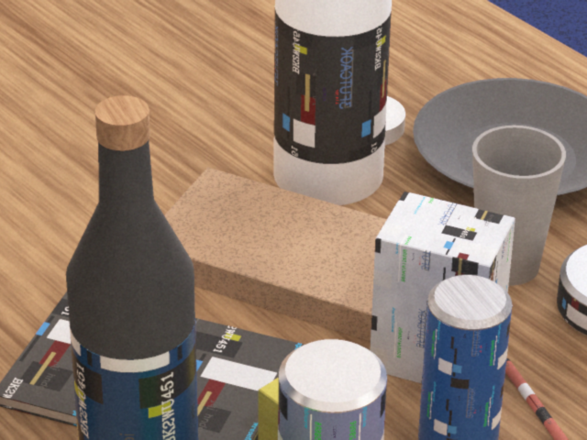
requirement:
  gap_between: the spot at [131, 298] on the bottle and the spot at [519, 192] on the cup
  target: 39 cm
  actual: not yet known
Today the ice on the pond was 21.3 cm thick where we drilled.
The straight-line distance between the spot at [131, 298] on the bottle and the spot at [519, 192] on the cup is 37.1 cm.
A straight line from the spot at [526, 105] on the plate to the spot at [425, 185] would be 13.4 cm long.
